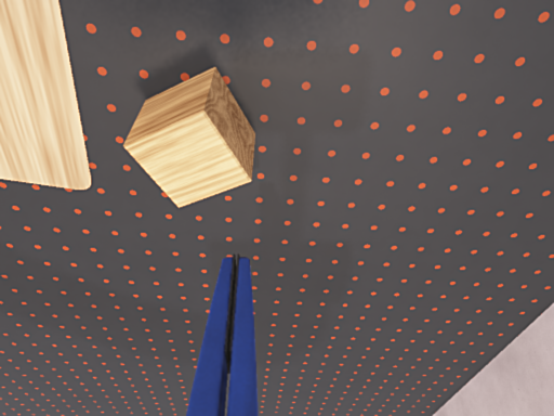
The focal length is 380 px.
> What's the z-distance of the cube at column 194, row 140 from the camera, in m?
about 0.178 metres
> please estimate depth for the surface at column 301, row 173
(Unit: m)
about 0.25 metres
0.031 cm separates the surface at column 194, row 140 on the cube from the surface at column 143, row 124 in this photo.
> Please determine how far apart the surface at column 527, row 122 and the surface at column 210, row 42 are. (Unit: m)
about 0.185 metres
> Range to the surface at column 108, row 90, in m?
about 0.209 metres
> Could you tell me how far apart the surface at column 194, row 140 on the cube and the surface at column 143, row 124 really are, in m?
That 0.031 cm doesn't fit this picture. I'd estimate 0.031 metres.
